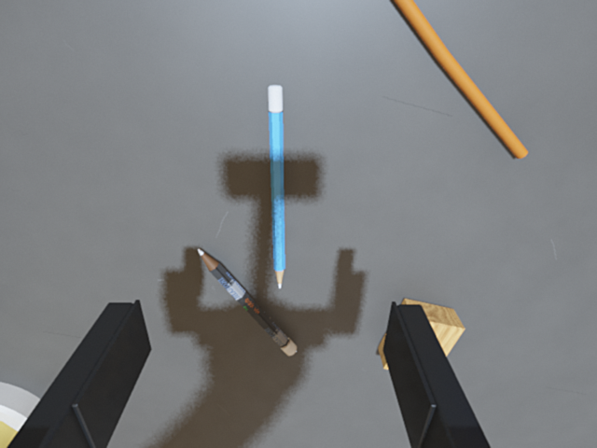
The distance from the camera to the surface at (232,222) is 8.6 inches.
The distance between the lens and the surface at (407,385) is 4.1 inches.
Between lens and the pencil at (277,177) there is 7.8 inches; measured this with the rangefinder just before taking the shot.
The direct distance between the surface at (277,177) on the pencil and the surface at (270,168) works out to 0.4 inches.
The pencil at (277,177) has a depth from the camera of 7.8 inches.
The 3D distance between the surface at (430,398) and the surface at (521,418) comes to 12.6 inches.
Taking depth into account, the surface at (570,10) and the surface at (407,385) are 7.5 inches apart.
